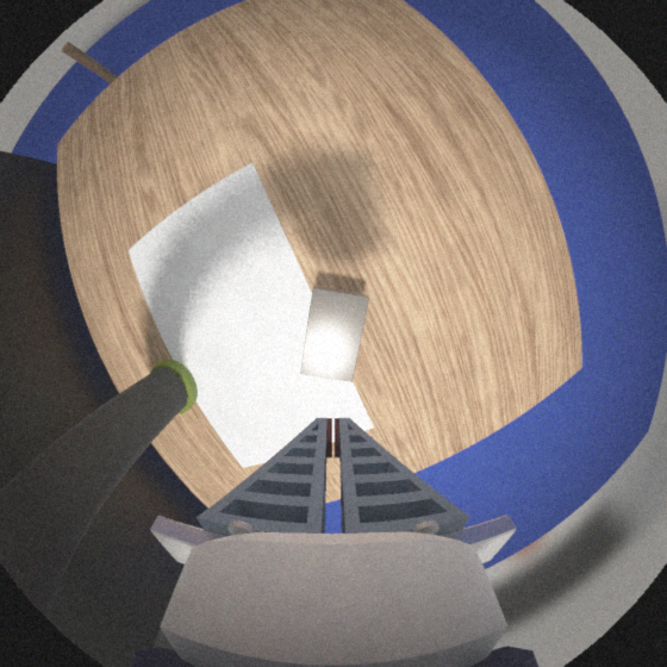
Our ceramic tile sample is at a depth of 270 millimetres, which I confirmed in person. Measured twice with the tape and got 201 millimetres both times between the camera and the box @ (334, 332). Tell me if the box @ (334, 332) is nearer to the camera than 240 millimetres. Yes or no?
Yes

